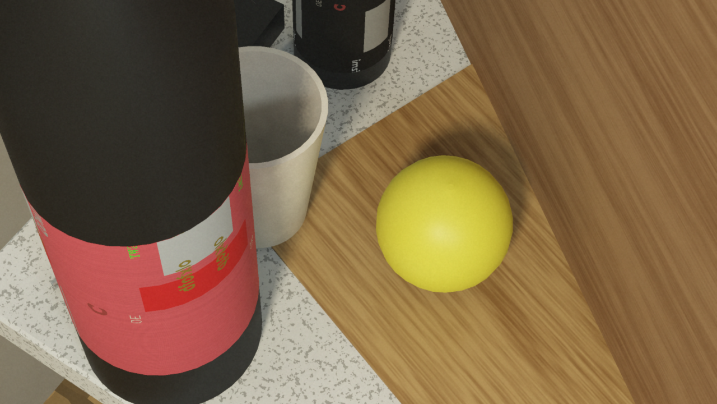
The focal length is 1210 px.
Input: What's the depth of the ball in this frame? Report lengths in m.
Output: The ball is at a depth of 0.559 m.
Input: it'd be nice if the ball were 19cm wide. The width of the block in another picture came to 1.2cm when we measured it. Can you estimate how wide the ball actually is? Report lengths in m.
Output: The true width of the ball is 0.065 m.
